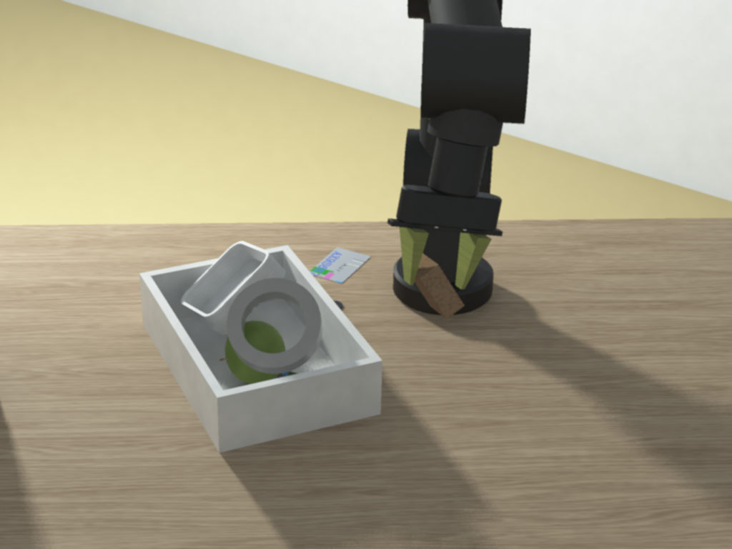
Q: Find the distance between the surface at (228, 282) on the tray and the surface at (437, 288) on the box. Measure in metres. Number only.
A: 0.37
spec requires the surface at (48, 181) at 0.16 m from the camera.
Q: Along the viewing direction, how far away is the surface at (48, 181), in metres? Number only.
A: 4.21
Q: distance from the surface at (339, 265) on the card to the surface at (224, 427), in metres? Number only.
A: 0.45
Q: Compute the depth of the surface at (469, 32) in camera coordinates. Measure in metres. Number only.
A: 1.58
